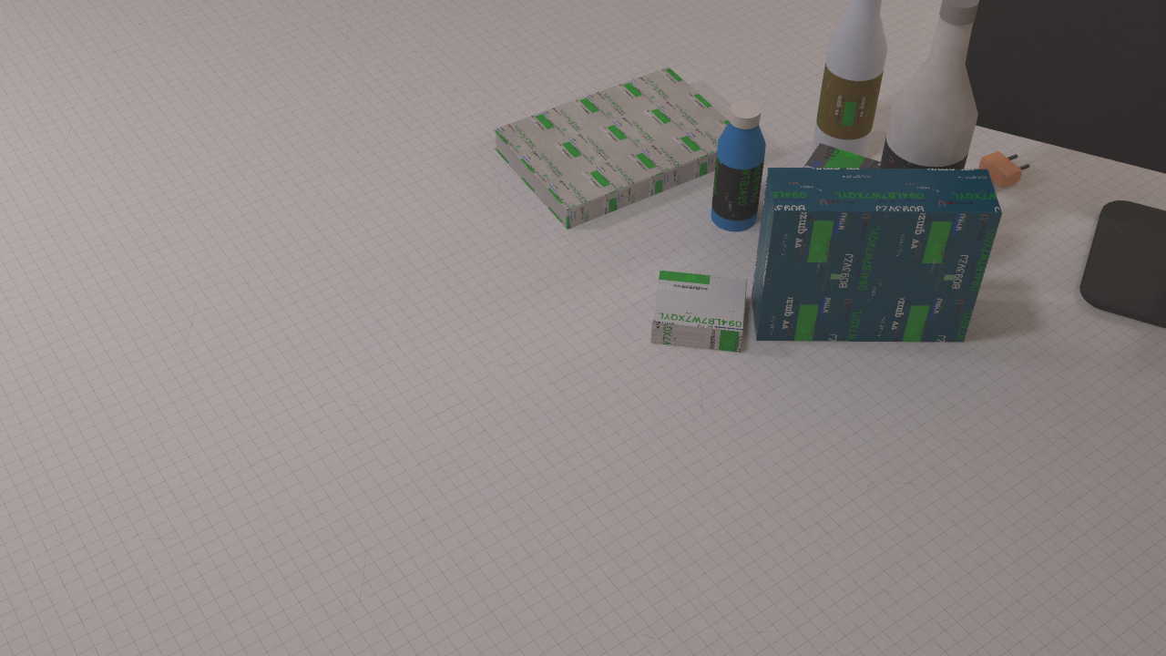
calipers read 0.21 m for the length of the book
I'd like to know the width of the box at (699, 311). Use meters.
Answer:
~0.08 m
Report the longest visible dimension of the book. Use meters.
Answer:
0.21 m
